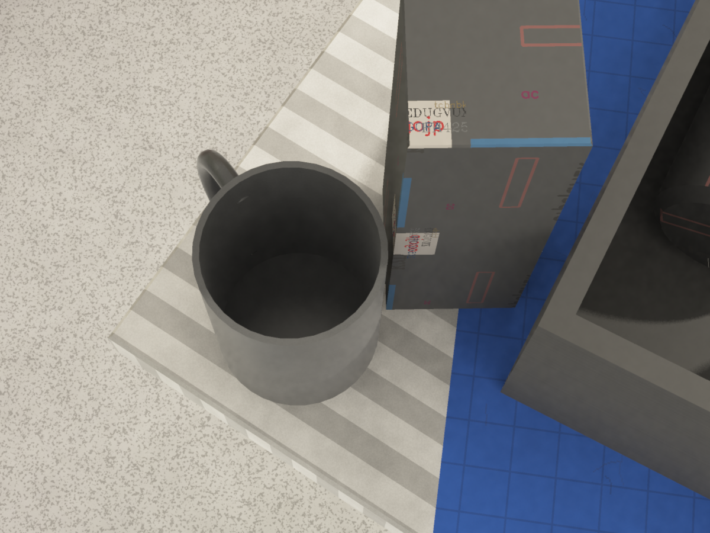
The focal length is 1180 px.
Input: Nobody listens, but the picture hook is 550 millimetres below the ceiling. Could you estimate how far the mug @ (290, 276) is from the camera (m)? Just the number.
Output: 0.615
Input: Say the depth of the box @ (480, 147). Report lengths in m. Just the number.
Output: 0.427
